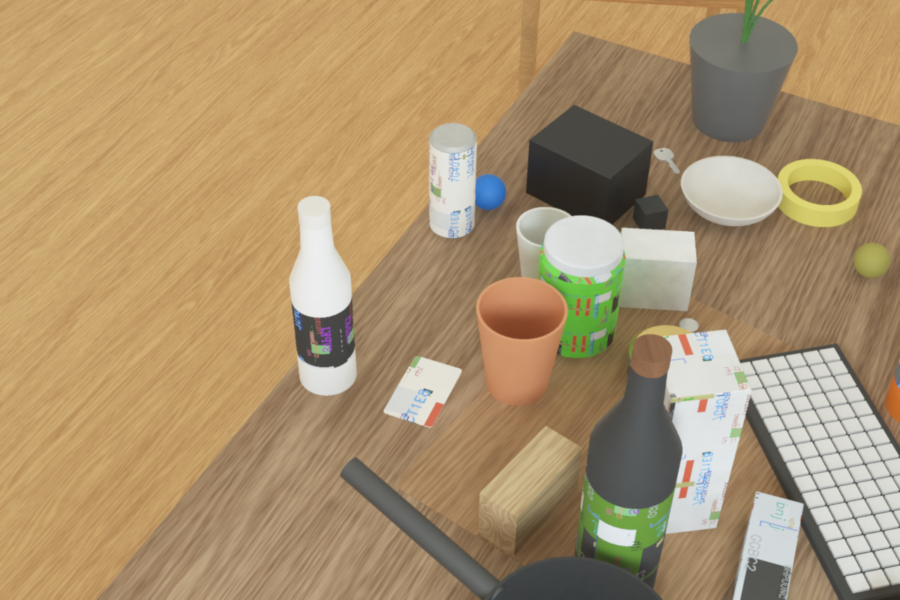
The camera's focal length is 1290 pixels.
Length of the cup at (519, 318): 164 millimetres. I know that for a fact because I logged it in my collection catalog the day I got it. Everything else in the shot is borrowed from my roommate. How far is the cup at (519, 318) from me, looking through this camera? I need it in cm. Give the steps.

Physical size = 16.4 cm (from the question)
Edges: (517, 276), (535, 400)
Size in pixels = sqrt((535 - 517)^2 + (400 - 276)^2) = 125 px
Depth = focal length * physical size / size in pixels = 1290 * 16.4 / 125 = 169.2 cm
